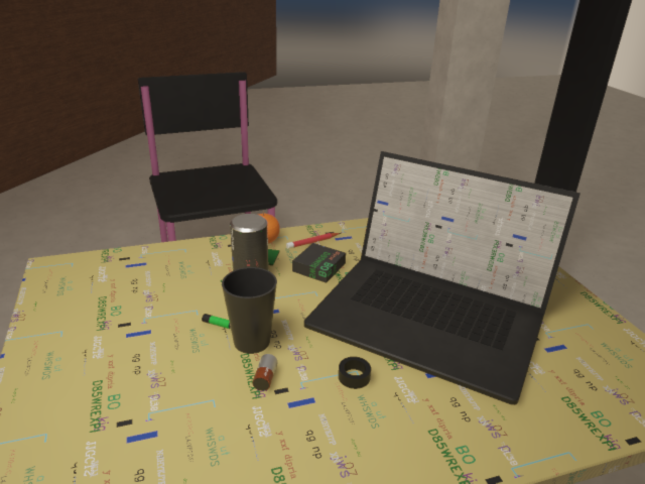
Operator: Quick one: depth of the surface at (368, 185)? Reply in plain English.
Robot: Estimated at 3.348 m.
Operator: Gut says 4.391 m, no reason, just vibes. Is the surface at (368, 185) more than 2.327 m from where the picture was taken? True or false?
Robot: True
